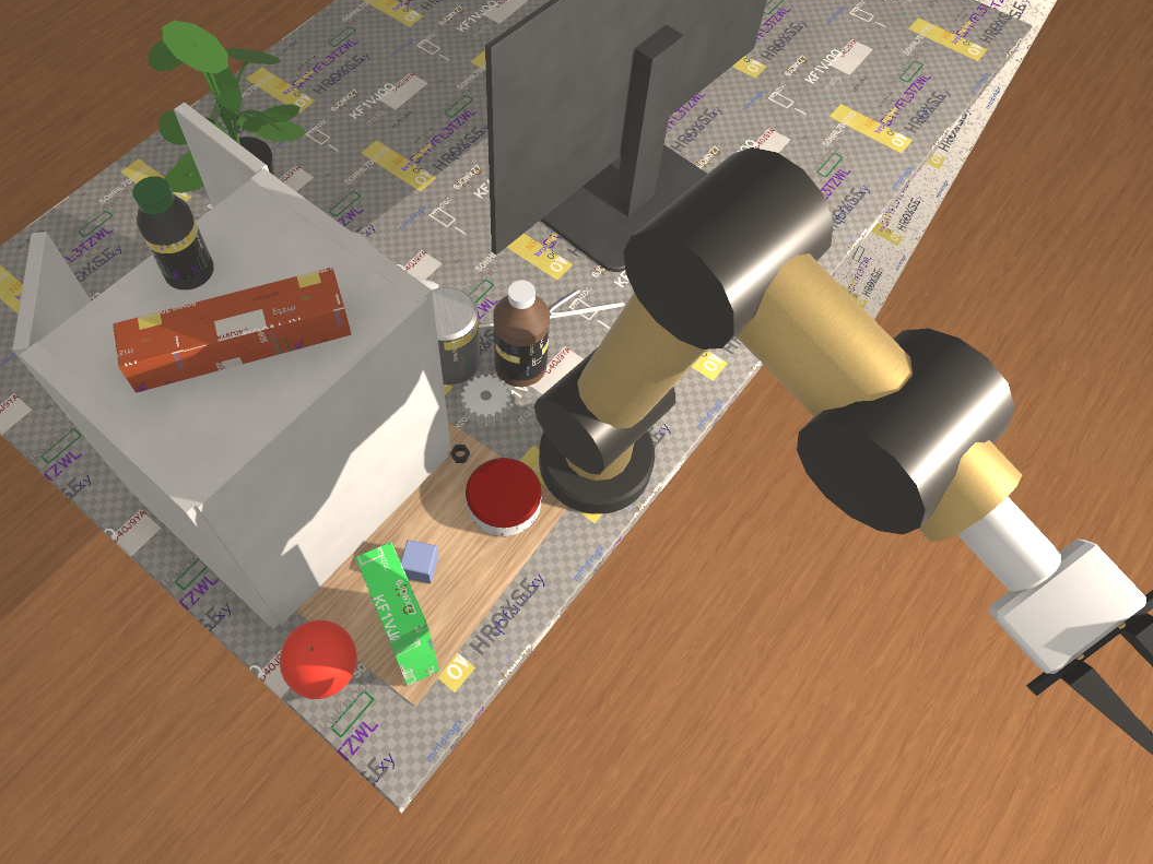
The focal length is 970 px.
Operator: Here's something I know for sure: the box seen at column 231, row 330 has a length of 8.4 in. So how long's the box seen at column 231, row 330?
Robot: 8.4 in
